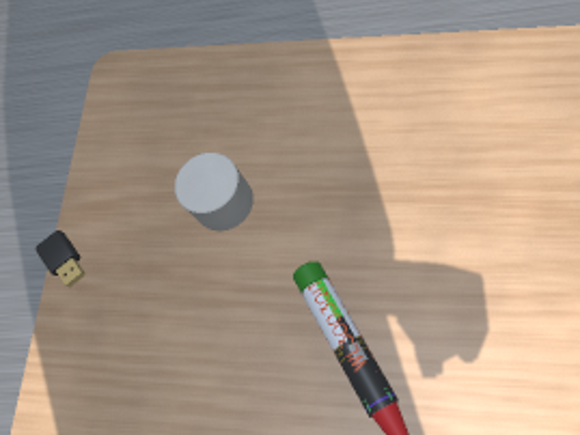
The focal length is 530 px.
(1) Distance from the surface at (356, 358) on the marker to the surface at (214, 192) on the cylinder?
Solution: about 11.8 centimetres
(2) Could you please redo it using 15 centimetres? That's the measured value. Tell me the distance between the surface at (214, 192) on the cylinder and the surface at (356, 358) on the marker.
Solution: 15 centimetres
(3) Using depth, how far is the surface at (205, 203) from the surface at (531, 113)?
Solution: about 23.6 centimetres
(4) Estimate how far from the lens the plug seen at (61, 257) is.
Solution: about 42 centimetres
